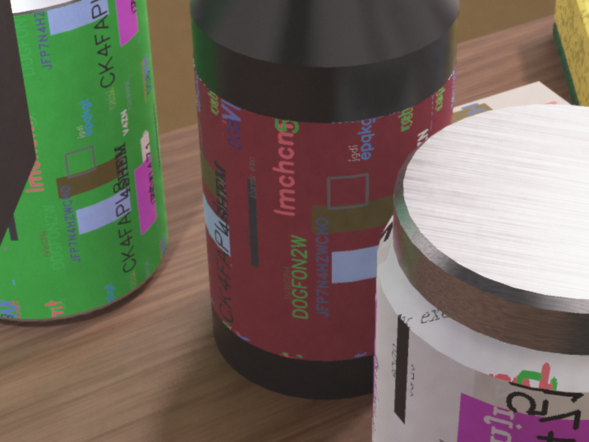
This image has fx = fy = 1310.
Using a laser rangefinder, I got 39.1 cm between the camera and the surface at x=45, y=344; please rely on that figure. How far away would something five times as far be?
195.5 cm

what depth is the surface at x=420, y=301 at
27.8 cm

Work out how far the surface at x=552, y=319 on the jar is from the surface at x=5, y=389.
18.2 cm

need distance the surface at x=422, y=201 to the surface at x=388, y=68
4.4 cm

